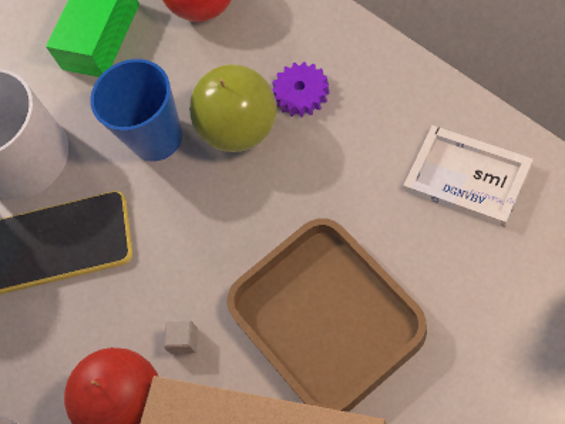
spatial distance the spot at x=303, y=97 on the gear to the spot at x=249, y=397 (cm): 29
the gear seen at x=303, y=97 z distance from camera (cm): 80
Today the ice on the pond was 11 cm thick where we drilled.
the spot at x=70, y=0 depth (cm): 86
